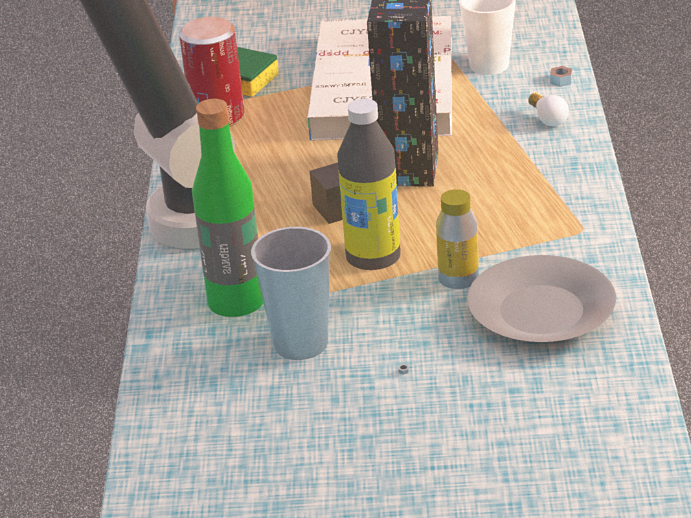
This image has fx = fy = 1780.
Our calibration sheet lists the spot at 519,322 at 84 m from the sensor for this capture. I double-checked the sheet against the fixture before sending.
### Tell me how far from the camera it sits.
84 m can't be right. It looks like about 1.8 m.

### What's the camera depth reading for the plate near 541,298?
1.8 m.

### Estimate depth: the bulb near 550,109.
2.1 m.

